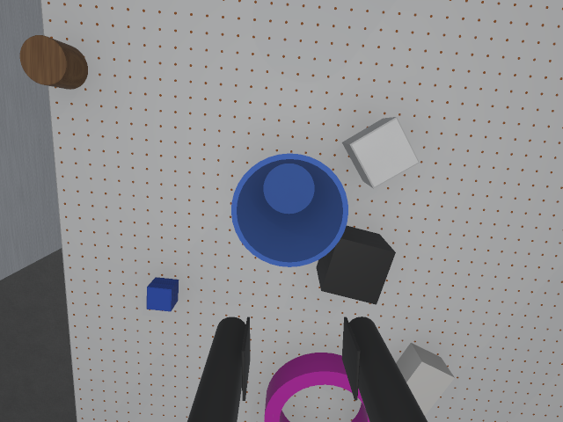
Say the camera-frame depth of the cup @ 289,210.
263 mm
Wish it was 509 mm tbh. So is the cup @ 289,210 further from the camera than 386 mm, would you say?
nope
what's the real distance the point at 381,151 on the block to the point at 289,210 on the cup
83 mm
